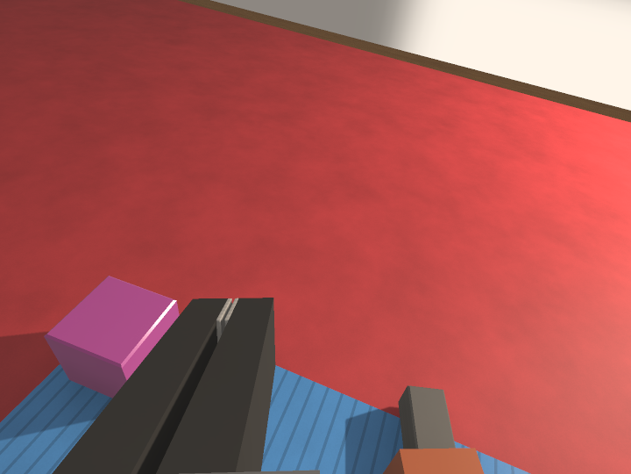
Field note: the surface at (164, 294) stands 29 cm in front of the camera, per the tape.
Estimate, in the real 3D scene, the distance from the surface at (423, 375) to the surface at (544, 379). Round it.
Around 9 cm

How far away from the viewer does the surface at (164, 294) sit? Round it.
29 cm

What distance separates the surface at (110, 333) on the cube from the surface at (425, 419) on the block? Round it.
Around 18 cm

